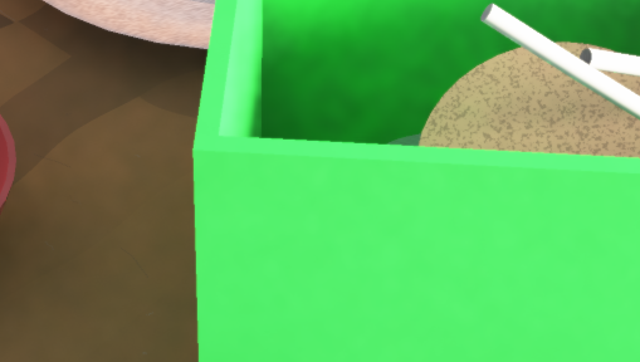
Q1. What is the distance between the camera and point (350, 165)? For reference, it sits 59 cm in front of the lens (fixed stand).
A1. 59 cm

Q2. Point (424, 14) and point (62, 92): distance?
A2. around 18 cm

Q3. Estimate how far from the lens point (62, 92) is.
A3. around 87 cm

